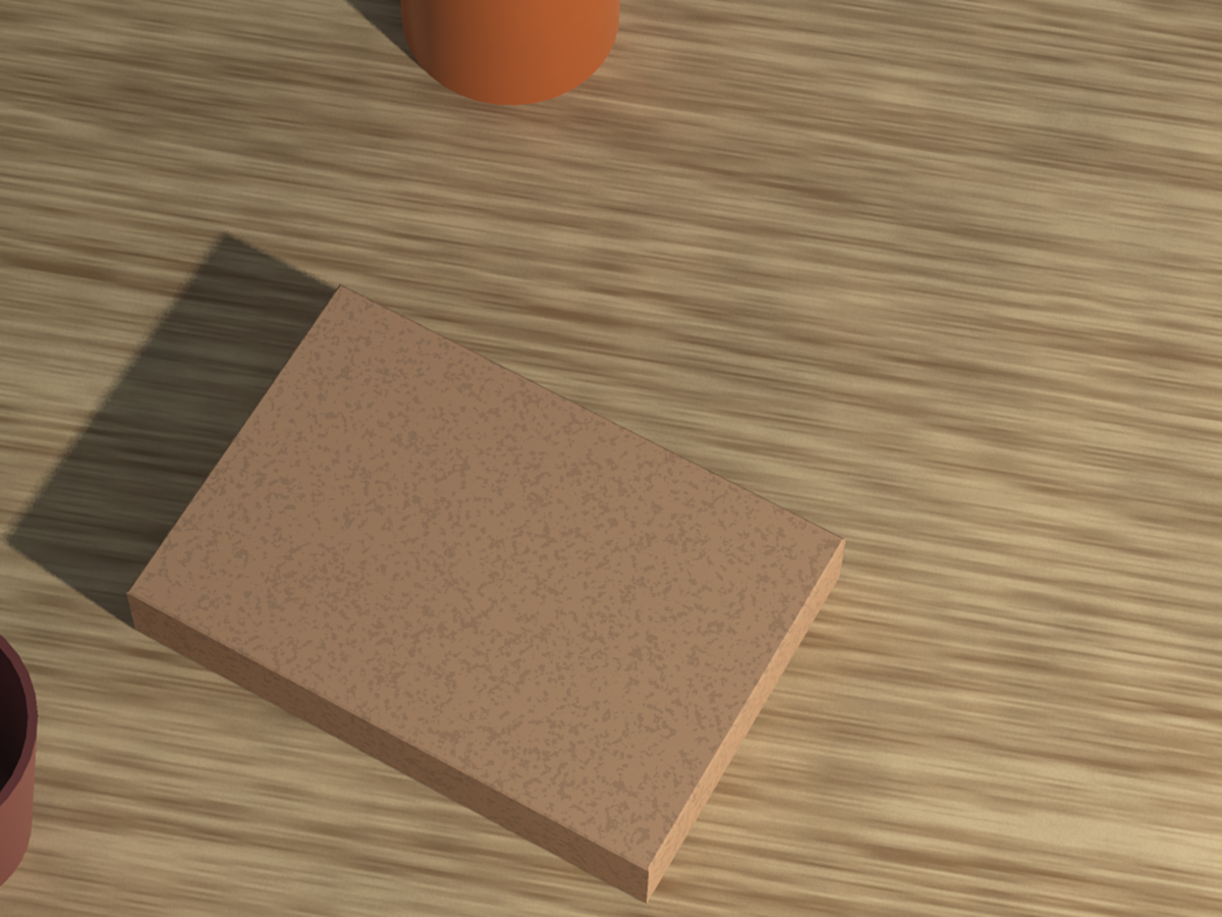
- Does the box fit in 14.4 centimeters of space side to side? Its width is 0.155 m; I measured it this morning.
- nope
